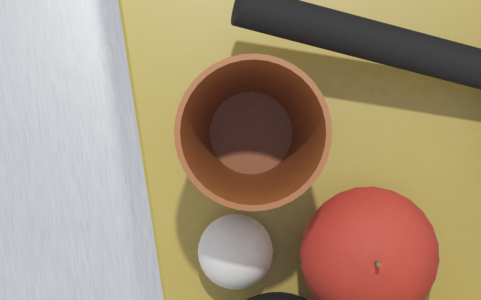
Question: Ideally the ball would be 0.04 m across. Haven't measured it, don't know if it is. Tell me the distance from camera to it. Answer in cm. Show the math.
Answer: Physical span ≈ 4.2 cm
Edge pixels: (209, 277), (261, 225)
Span in the image = √((261 - 209)² + (277 - 225)²) = 74 px
Focal length ≈ 1160 px
Depth = focal length × physical span / span in the image = 1160 × 4.2 / 74 = 65.8 cm
